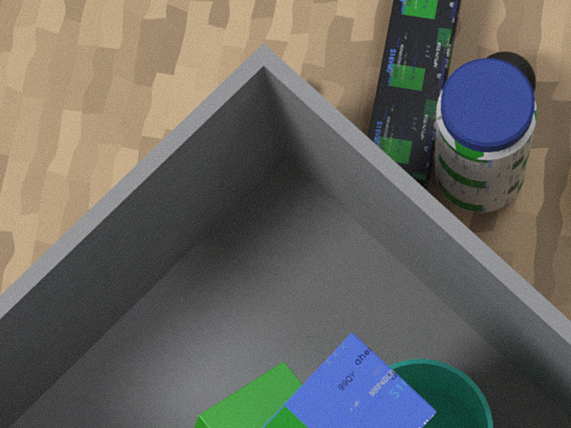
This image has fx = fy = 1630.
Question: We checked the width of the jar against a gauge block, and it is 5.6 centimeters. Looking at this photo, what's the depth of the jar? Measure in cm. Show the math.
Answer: Physical span ≈ 5.6 cm (your figure)
Edge pixels: (436, 133), (532, 136)
Apparent span = sqrt((532 - 436)^2 + (136 - 133)^2) = 96 px
Distance from the camera = focal length * physical span / apparent span = 1630 * 5.6 / 96 = 95.1 cm
